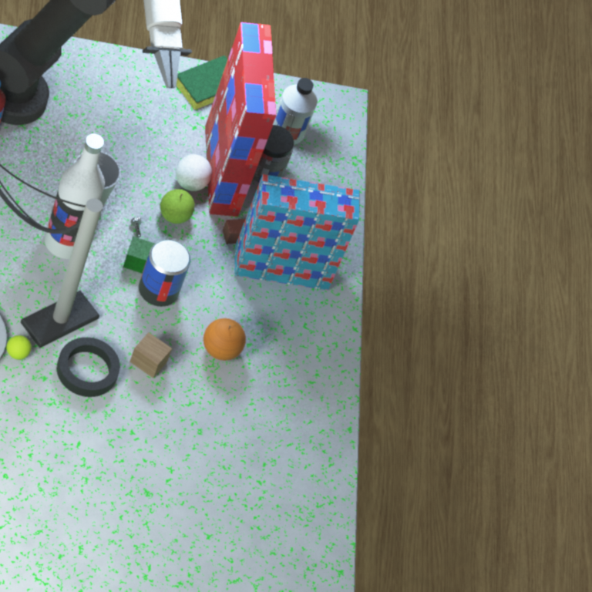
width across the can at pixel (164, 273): 7 cm
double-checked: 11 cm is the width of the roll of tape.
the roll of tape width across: 11 cm
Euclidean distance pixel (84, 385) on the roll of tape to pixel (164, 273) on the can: 25 cm
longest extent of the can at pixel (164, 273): 13 cm
